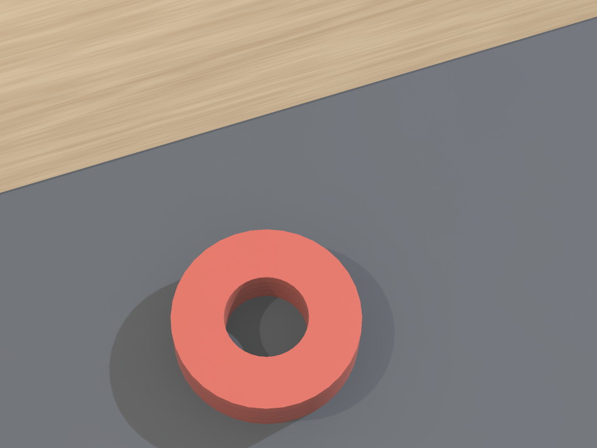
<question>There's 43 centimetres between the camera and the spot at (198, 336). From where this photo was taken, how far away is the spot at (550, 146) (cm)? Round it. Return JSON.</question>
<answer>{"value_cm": 48}</answer>
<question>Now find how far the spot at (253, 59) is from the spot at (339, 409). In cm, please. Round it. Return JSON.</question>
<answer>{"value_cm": 50}</answer>
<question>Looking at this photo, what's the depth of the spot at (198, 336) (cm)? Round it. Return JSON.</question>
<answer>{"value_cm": 43}</answer>
